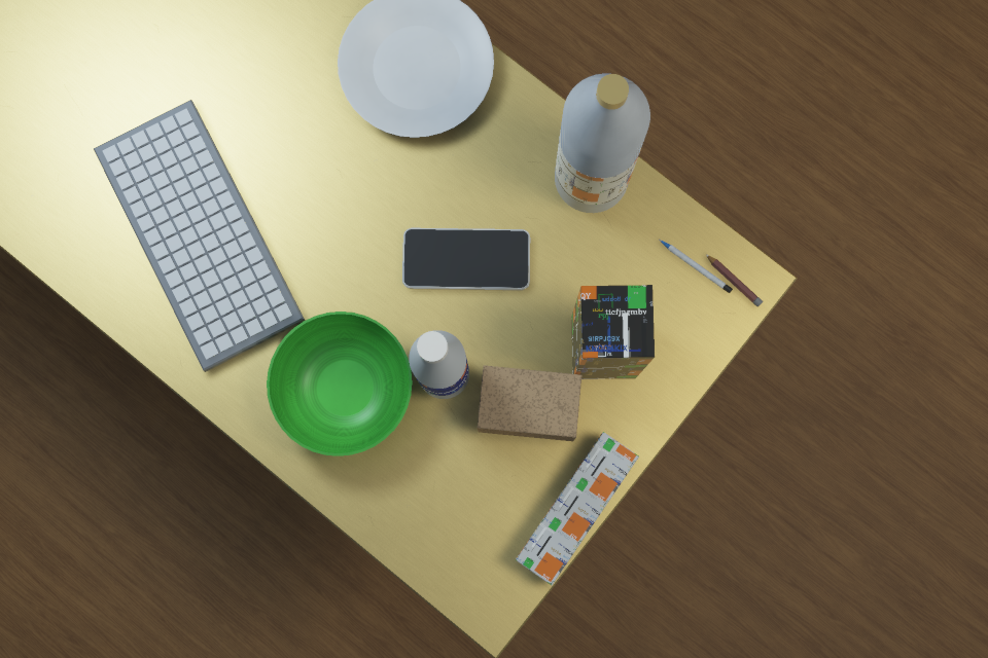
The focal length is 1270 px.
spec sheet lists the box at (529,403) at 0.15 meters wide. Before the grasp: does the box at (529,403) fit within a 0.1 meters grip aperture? nope
